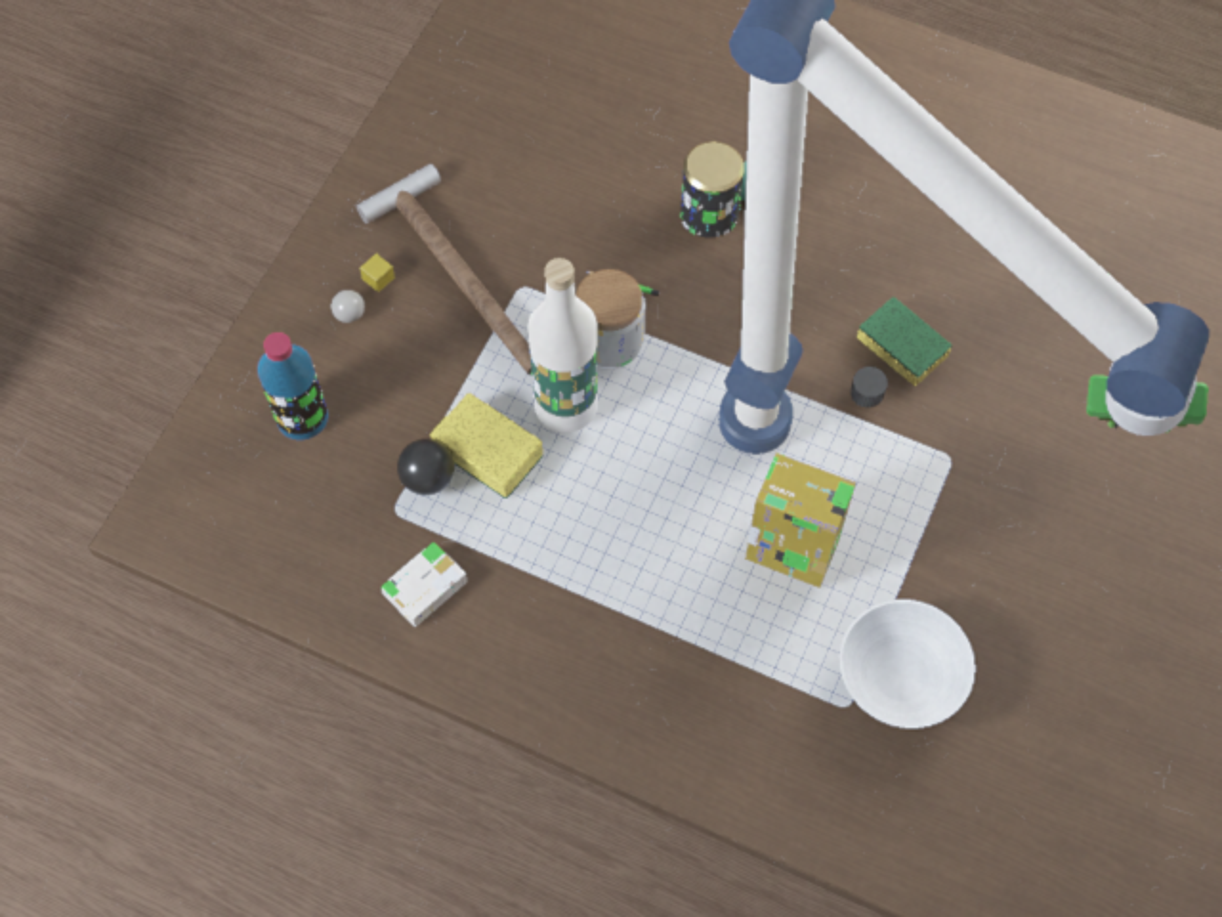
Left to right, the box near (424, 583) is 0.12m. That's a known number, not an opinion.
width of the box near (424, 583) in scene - 0.12m
